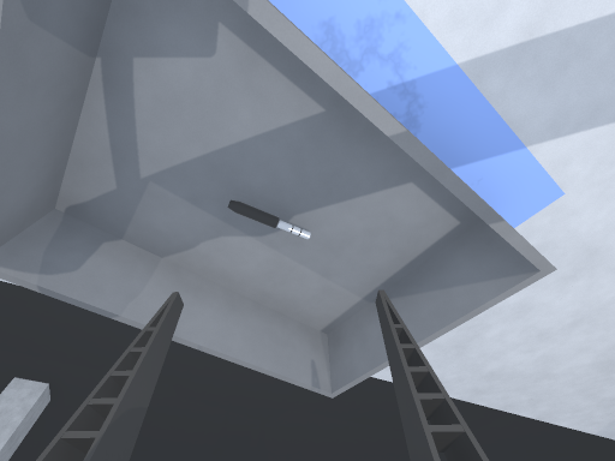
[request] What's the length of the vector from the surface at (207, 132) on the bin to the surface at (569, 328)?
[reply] Approximately 43.9 centimeters
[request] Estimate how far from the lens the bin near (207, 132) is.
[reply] Approximately 18.8 centimeters
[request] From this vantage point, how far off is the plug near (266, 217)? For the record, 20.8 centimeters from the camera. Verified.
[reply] 20.8 centimeters
